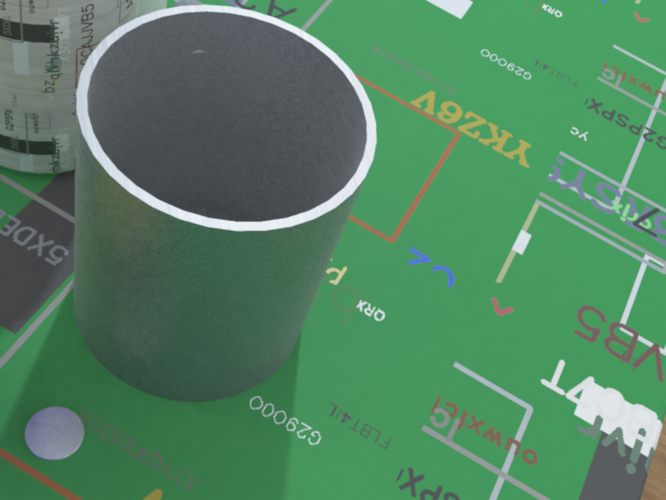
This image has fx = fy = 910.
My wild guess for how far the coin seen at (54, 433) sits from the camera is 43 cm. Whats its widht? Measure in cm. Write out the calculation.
Depth: about 31.9 cm
Endpoints: (25, 433), (83, 433)
Size in pixels = 83 - 25 = 58 px
Real size = depth * size in pixels / focal length = 31.9 * 58 / 910 = 2.0 cm
